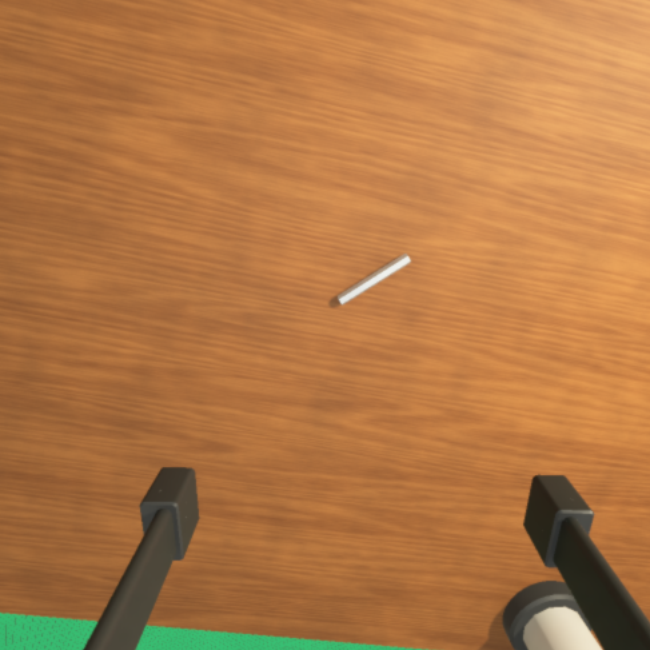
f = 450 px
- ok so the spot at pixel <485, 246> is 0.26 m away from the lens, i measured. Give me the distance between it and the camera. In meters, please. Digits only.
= 0.26
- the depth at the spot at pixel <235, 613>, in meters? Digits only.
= 0.324
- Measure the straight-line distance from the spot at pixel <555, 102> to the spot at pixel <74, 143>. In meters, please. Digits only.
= 0.255
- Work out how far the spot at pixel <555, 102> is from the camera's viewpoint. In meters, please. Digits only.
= 0.241
